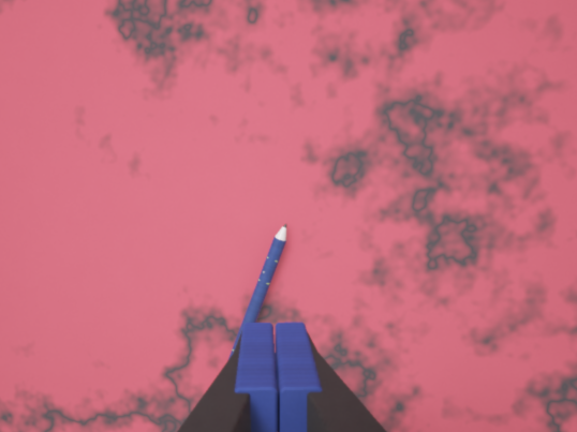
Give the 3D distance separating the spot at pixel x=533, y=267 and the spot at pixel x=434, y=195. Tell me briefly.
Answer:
Around 6.1 cm, point to point.
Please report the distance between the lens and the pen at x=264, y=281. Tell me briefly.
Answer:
Looks like 23 cm.
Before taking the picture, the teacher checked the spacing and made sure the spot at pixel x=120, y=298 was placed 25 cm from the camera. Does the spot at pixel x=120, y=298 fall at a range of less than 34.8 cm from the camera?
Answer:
Yes
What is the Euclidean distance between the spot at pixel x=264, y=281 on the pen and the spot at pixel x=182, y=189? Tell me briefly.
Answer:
6.9 cm
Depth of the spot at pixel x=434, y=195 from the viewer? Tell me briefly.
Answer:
22.9 cm from the camera.
